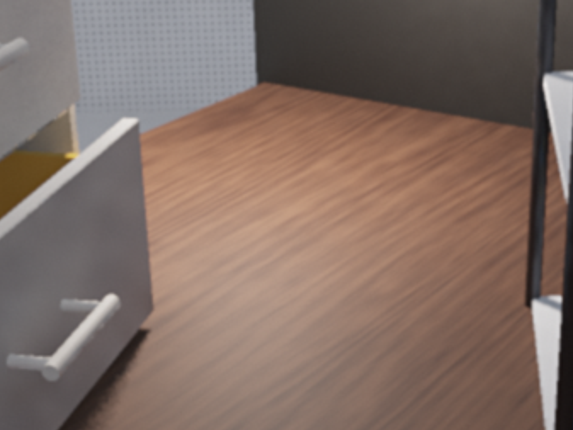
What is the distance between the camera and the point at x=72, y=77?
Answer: around 40.2 in
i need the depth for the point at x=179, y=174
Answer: around 55.6 in
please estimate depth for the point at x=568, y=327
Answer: around 28.9 in
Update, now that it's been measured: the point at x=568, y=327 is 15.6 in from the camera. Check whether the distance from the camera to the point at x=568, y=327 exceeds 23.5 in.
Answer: no
